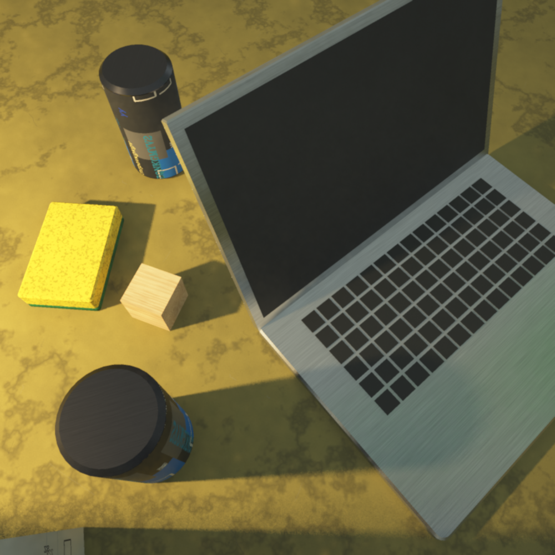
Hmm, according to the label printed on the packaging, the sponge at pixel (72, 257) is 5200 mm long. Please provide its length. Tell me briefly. That 5200 mm doesn't fit this picture. I'd estimate 108 mm.
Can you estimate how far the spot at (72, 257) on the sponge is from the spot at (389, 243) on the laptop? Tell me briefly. approx 309 mm
